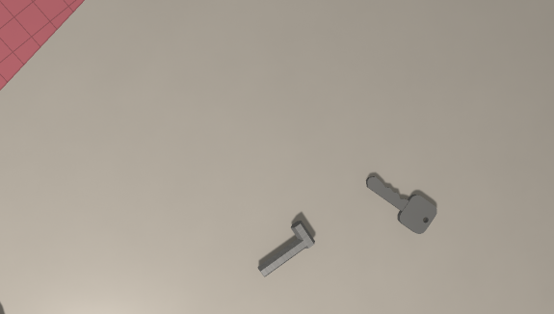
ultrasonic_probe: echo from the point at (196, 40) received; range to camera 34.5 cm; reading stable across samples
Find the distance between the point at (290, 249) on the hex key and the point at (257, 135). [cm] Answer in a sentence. It comes to 9 cm.
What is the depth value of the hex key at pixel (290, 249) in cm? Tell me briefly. 36.6 cm from the camera.
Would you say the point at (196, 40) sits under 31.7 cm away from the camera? no
